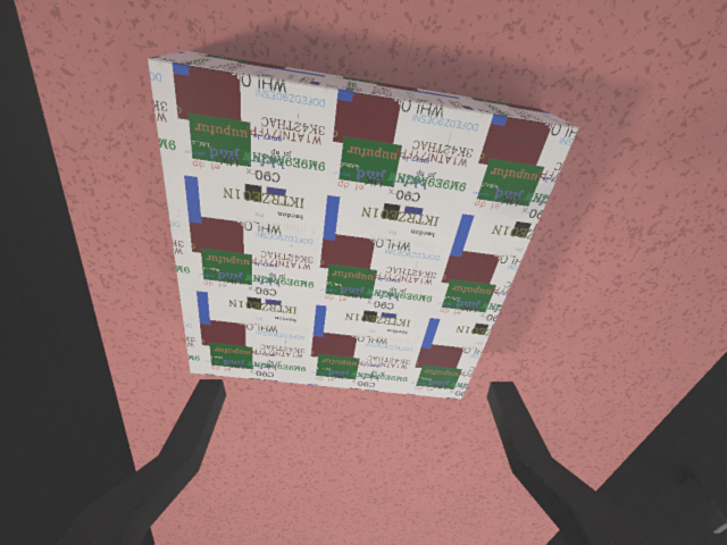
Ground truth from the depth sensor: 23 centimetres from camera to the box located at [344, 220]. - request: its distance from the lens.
23 centimetres
